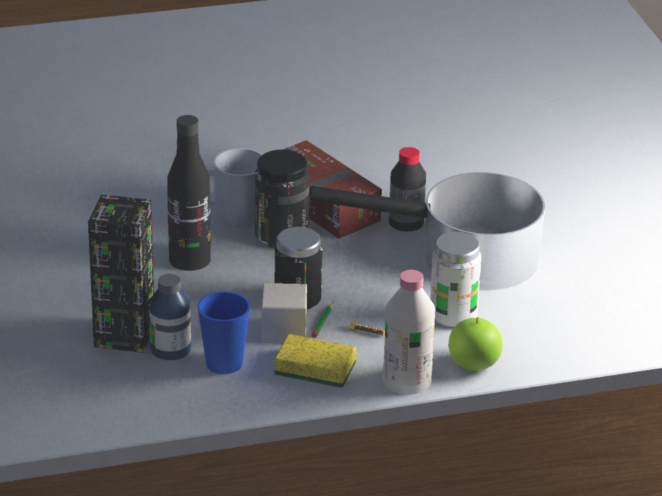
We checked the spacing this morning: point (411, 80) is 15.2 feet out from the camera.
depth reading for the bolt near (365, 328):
12.7 feet
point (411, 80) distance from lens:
15.2 feet
